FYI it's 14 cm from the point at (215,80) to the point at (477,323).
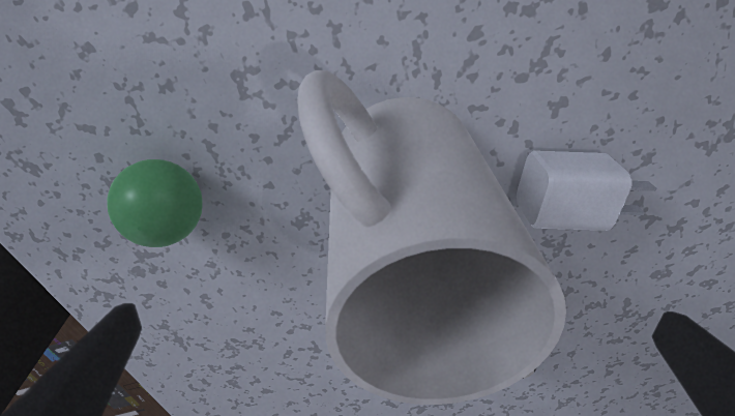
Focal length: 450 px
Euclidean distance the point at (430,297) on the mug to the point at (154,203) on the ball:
11.5 cm
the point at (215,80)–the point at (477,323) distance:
14 cm
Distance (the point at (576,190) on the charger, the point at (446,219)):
9.9 cm
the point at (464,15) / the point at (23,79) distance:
18.1 cm
